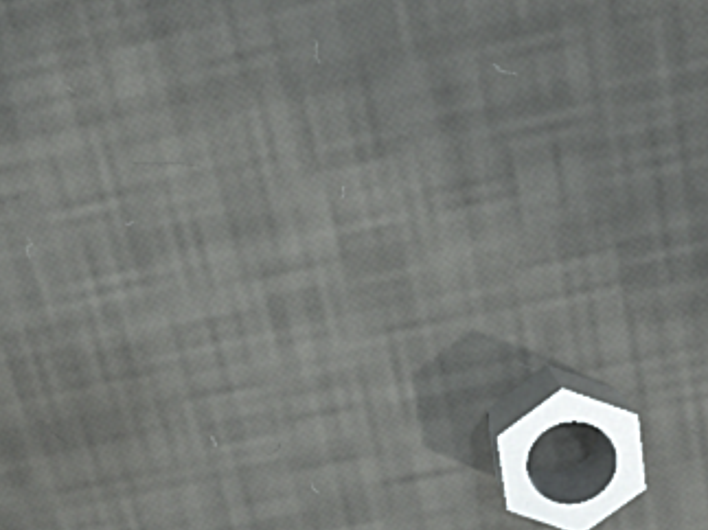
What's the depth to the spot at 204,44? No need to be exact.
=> 17 centimetres.
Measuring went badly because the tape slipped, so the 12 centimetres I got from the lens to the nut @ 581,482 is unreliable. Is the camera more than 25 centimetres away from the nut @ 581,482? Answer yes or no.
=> No.
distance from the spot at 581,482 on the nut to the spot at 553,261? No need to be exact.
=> 4 centimetres.
